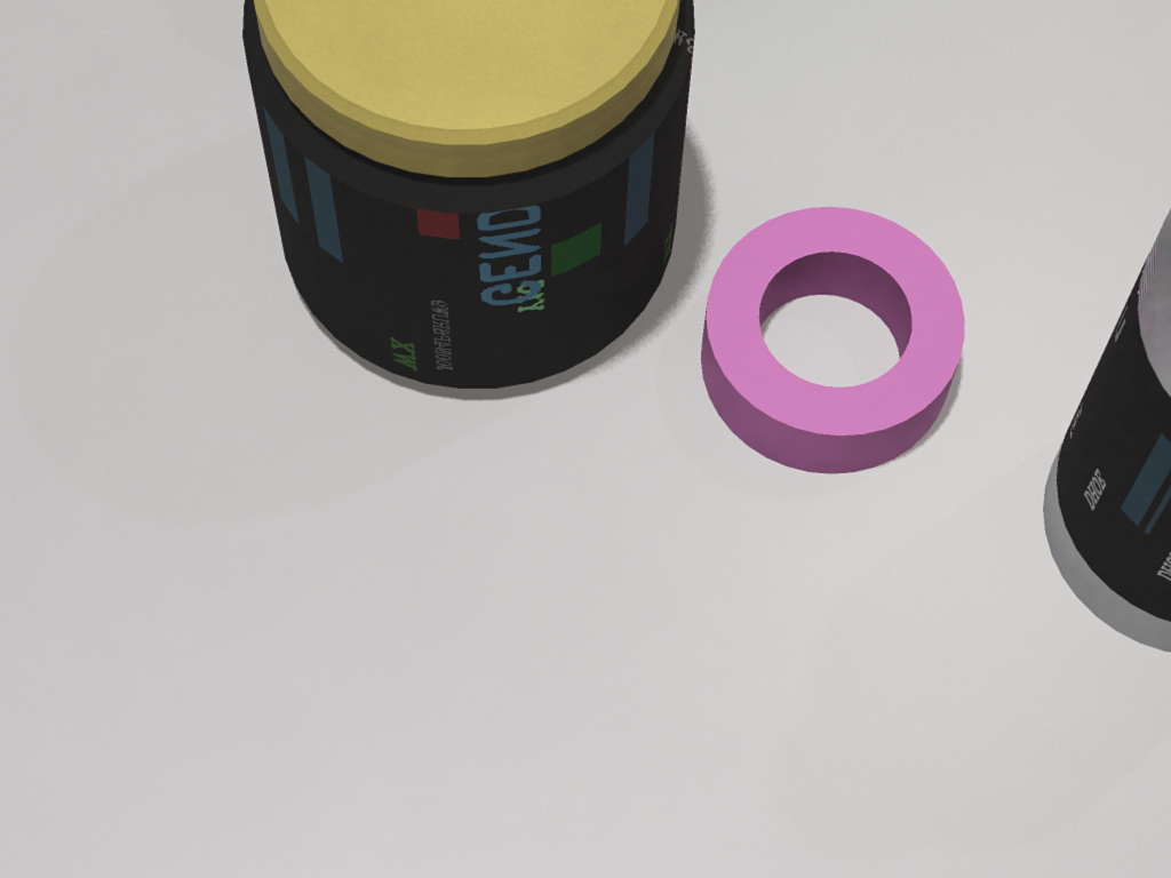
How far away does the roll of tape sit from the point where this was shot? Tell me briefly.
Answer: 51.4 cm.
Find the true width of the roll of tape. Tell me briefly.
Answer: roughly 5.3 cm
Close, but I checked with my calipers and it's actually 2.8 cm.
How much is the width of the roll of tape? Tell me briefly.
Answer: 2.8 cm
